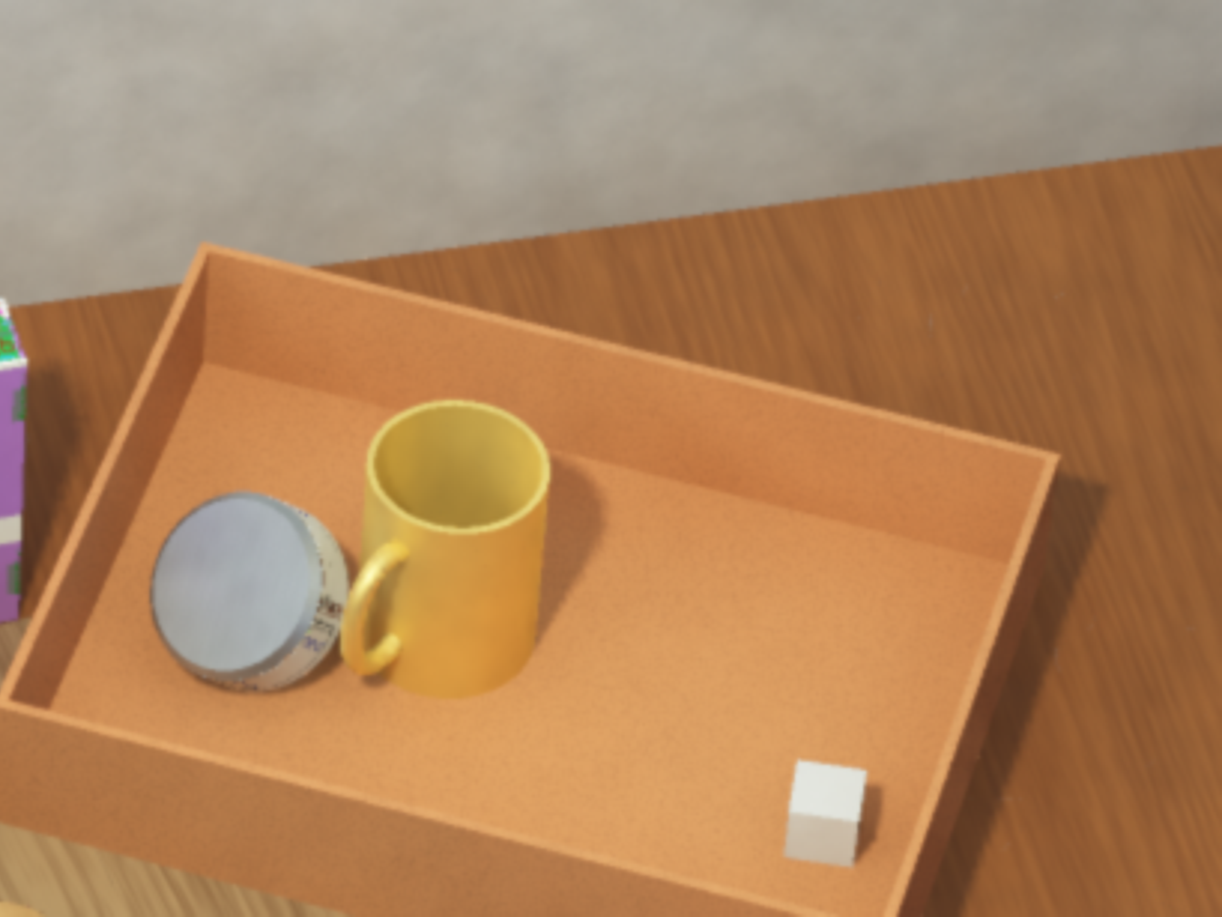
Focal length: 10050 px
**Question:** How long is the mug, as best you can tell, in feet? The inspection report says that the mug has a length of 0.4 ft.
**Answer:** 0.4 ft

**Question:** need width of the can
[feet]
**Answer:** 0.3 ft

